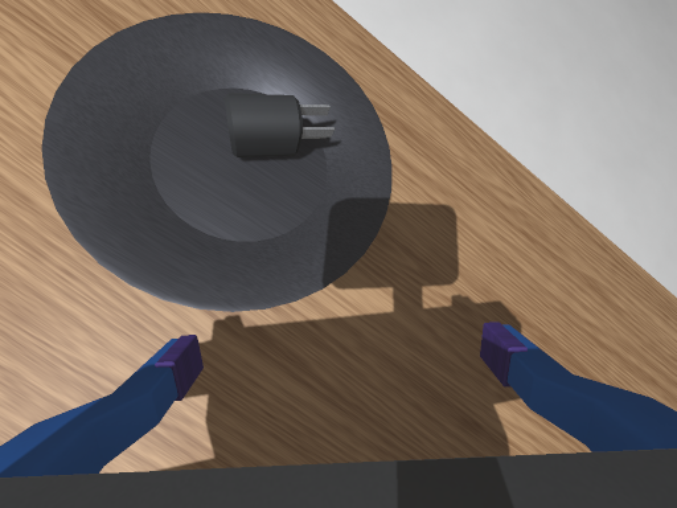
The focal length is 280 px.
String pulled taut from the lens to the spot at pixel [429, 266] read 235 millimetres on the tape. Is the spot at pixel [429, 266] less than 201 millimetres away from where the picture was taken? nope
